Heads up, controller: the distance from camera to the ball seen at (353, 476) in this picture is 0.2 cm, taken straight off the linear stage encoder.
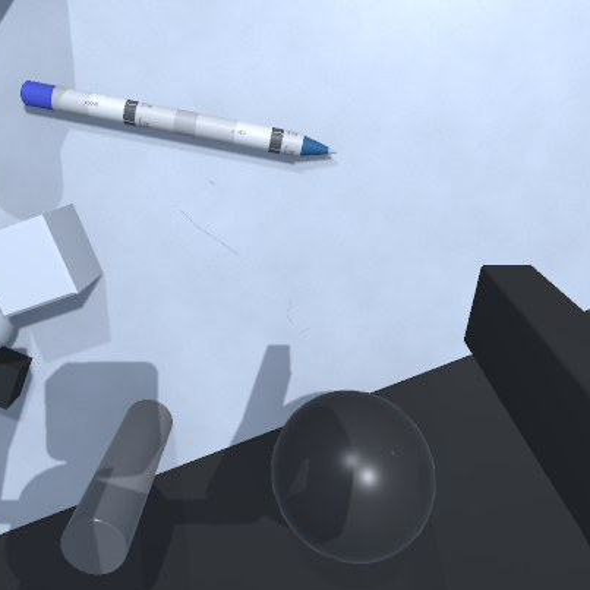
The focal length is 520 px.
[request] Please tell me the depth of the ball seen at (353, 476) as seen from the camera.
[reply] It looks closer to 0.205m, so I'd double-check that 0.2 cm.
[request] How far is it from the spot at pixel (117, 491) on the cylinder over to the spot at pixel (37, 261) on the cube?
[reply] Around 0.097m
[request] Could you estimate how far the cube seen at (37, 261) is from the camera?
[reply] Around 0.205m
